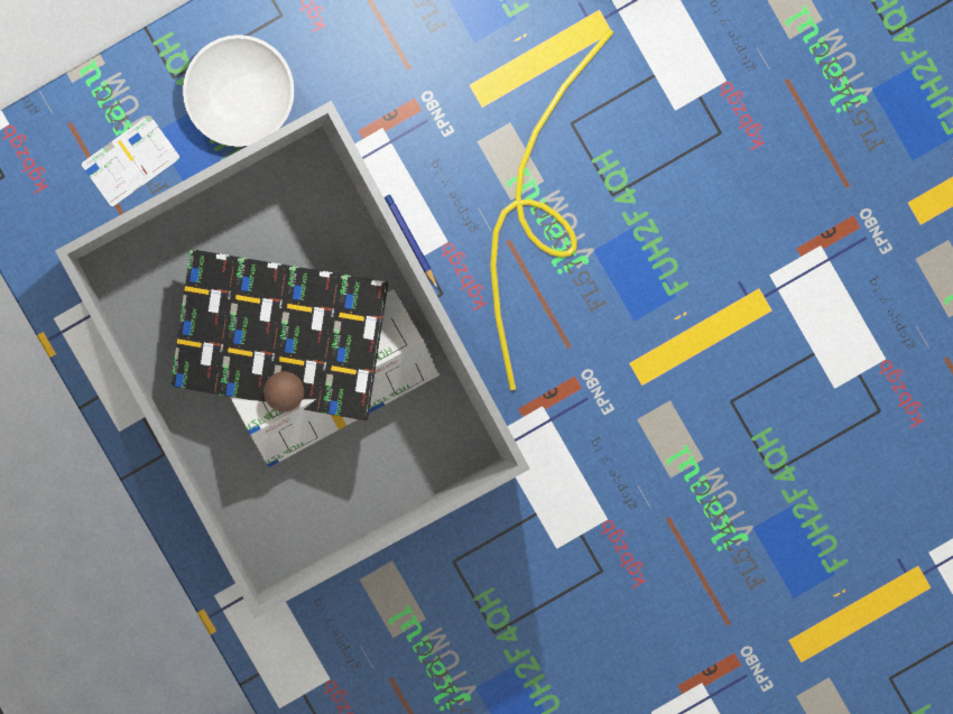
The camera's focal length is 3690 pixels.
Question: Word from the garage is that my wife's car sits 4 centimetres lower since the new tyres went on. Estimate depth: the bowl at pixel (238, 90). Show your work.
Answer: Actual size ≈ 11.1 cm
Edges: (190, 115), (286, 63)
Size in pixels = sqrt((286 - 190)^2 + (115 - 63)^2) = 109 px
Depth = focal length * actual size / size in pixels = 3690 * 11.1 / 109 = 375.8 cm
